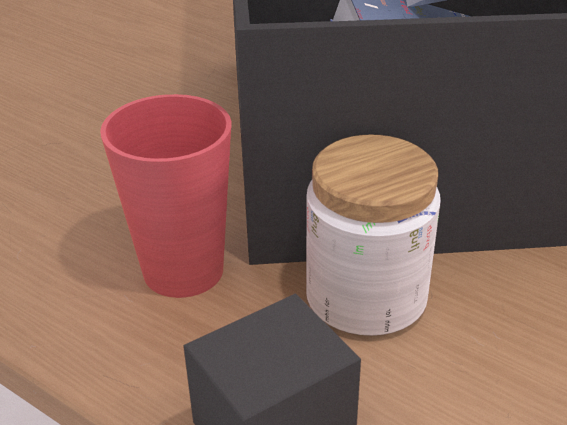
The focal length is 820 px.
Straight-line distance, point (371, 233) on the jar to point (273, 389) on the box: 10.8 centimeters.
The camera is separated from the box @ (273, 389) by 39.2 centimeters.
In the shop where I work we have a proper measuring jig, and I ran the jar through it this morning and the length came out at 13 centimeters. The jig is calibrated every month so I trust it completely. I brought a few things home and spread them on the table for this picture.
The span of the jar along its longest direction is 13 centimeters.
